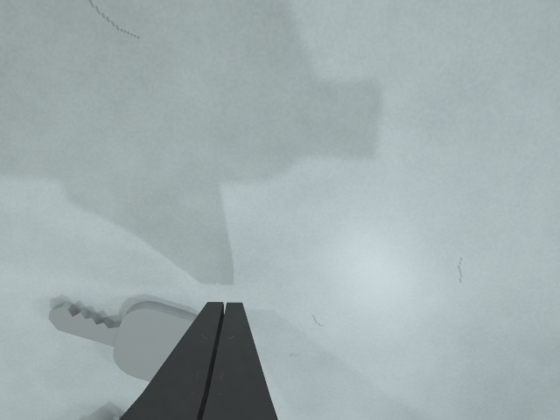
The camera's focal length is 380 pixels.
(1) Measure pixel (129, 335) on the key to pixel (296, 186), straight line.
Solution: 64 mm
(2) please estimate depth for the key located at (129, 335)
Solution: 107 mm
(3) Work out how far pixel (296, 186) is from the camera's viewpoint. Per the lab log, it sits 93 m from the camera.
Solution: 93 m can't be right. It looks like about 93 mm.
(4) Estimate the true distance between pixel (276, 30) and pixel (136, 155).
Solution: 43 mm
